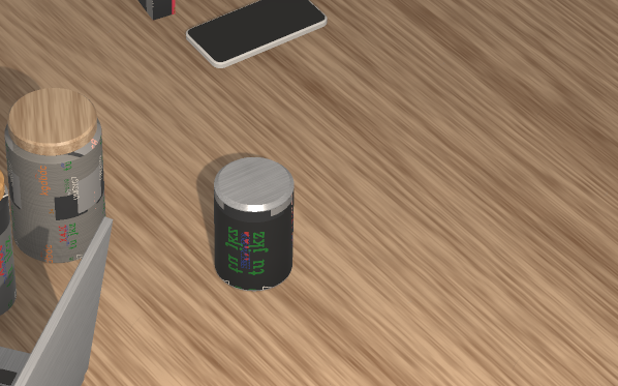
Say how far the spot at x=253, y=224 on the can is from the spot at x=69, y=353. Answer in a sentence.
My estimate is 0.8 feet.

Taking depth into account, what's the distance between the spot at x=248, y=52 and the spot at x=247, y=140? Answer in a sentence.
I get 0.4 feet.

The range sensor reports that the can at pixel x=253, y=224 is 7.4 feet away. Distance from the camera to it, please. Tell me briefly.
7.4 feet from the camera.

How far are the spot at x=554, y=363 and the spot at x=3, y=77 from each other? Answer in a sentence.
I get 2.2 feet.

